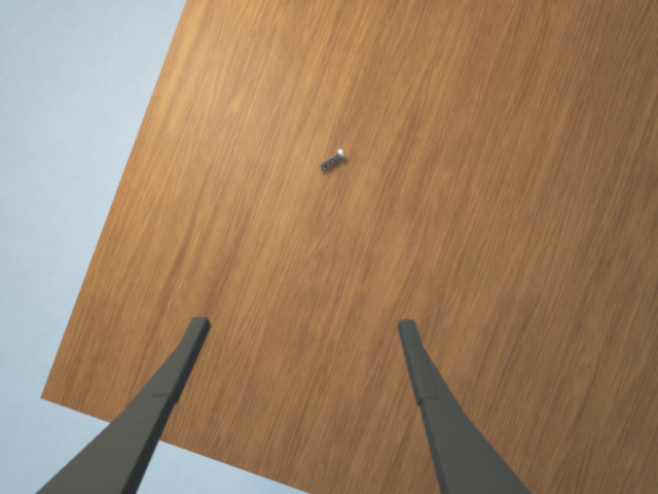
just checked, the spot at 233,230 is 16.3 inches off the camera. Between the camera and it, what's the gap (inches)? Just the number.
16.3
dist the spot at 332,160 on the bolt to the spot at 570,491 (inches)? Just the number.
27.1
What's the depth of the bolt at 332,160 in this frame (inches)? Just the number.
16
